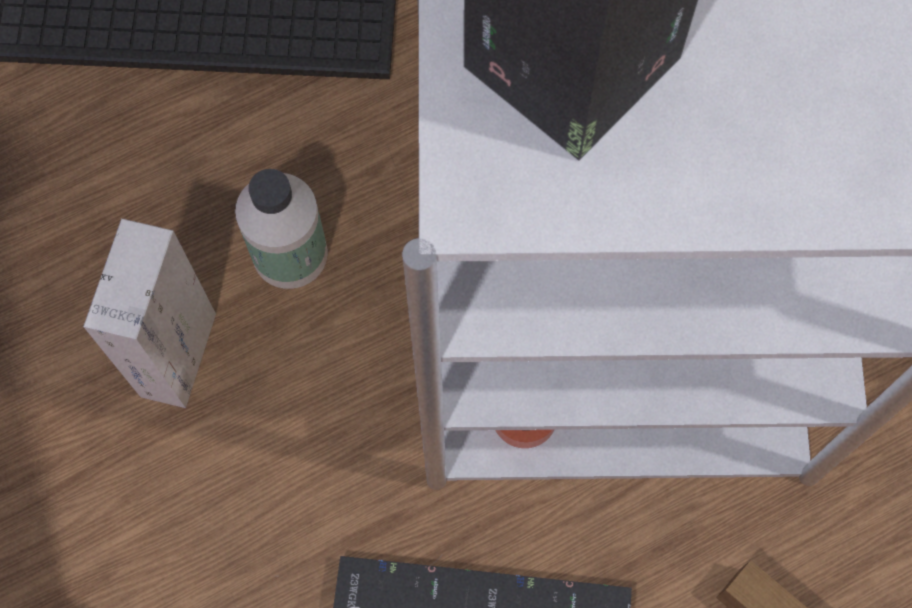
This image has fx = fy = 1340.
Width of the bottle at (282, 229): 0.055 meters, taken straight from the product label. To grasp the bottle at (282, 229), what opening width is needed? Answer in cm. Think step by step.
Physical size = 5.5 cm, as given
Answer: 5.5 cm
